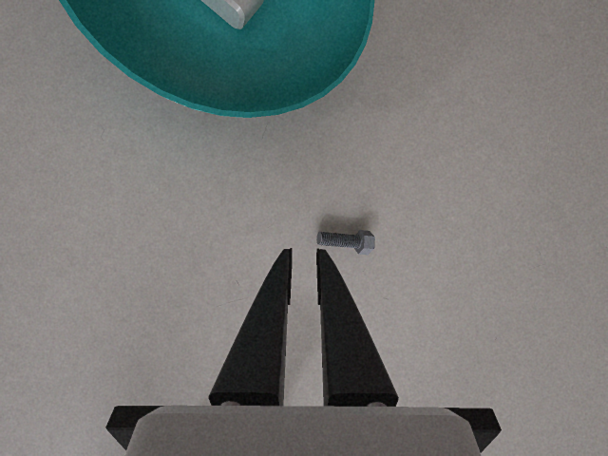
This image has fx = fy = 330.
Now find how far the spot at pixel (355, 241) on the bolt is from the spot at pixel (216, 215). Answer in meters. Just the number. 0.1
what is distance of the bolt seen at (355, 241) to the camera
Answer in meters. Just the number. 0.23
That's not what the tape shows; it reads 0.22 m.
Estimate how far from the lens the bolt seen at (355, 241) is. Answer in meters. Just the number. 0.22
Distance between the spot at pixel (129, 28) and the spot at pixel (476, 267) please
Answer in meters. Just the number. 0.29
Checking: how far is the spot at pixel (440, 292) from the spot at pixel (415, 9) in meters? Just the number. 0.22
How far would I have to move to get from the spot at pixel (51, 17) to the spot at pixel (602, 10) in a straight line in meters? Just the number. 0.48
